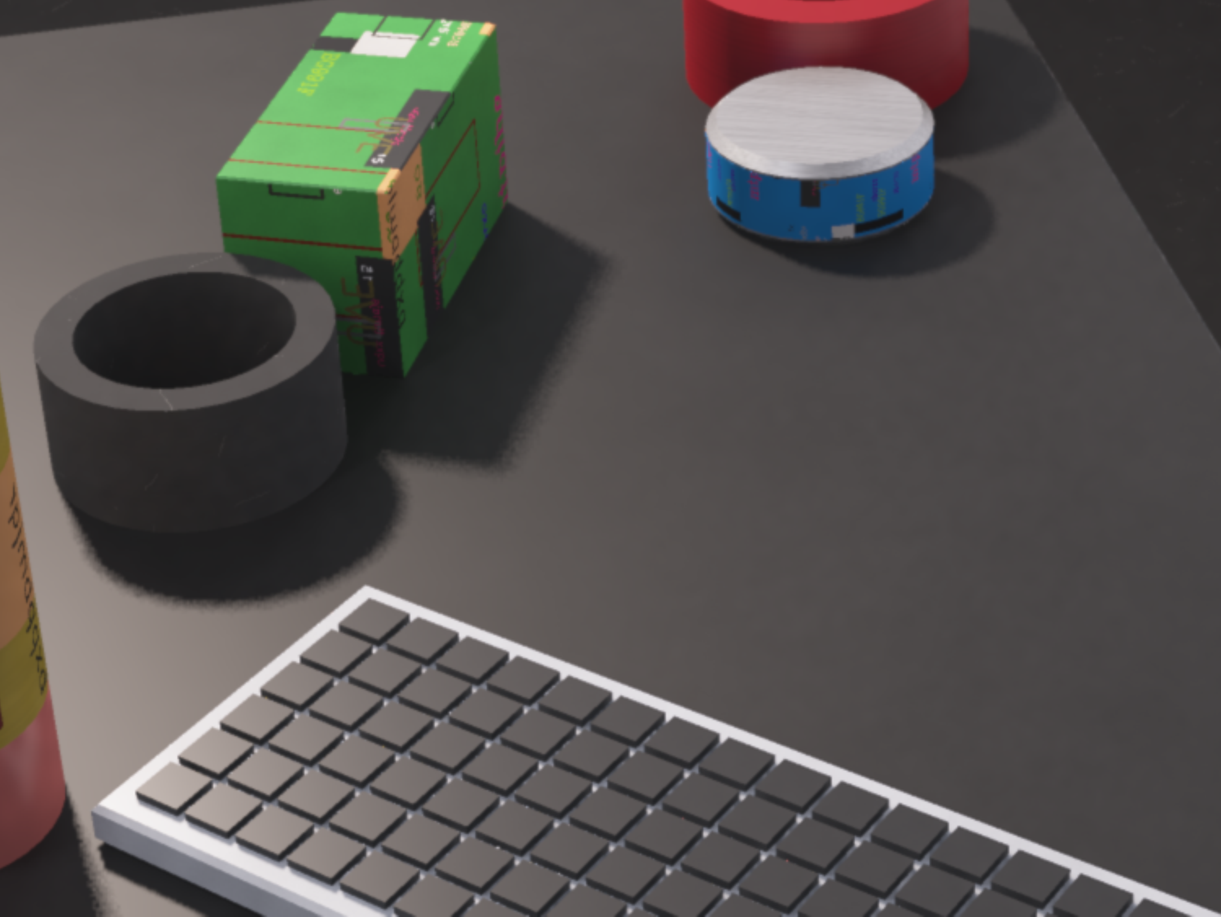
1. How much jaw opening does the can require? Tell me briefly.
roughly 0.083 meters
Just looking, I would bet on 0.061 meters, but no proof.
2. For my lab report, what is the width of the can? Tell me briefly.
0.083 meters wide.
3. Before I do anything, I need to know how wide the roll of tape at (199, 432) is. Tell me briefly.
Somewhere near 0.099 meters.
